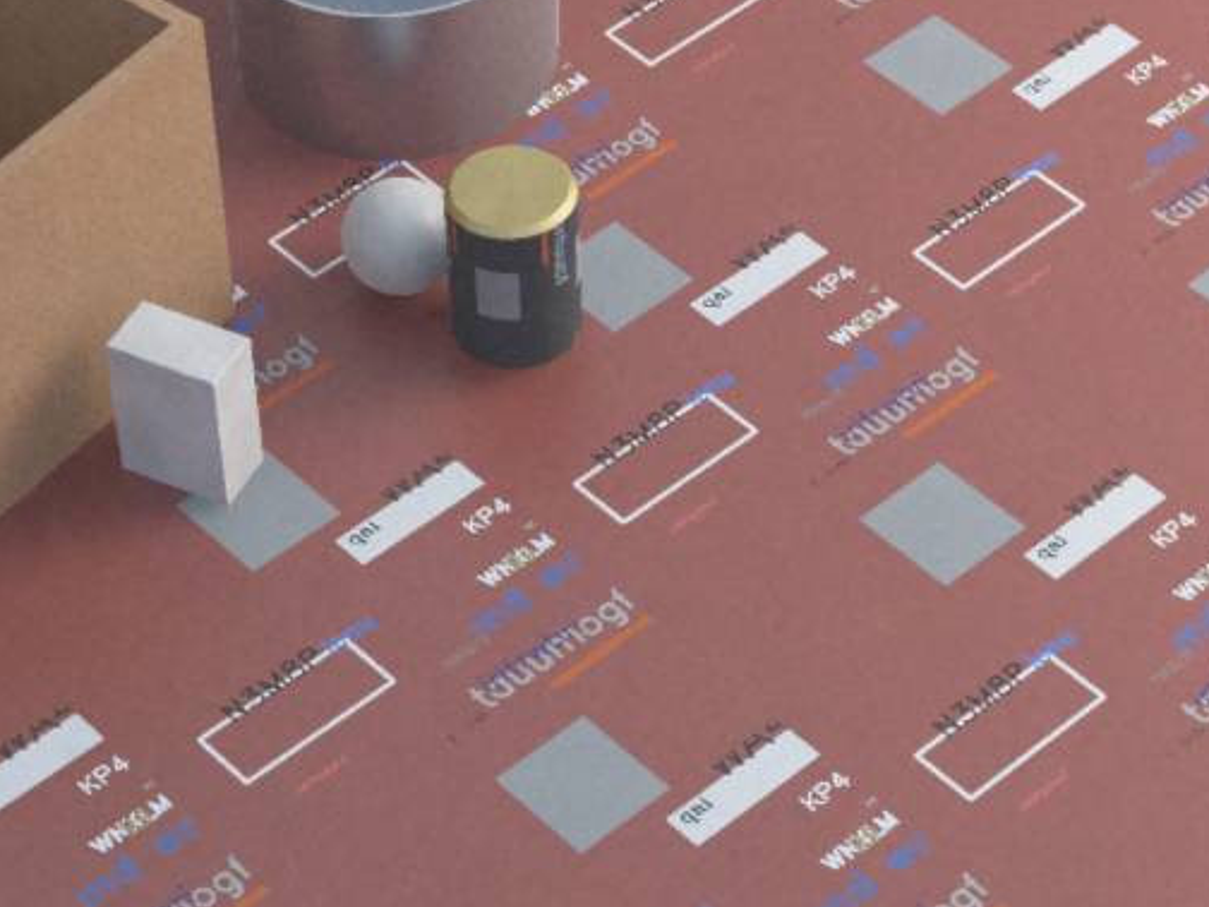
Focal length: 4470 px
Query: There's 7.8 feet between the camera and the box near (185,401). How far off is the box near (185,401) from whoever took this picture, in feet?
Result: 7.8 feet.
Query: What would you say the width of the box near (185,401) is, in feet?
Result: 0.3 feet
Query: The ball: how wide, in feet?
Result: 0.2 feet
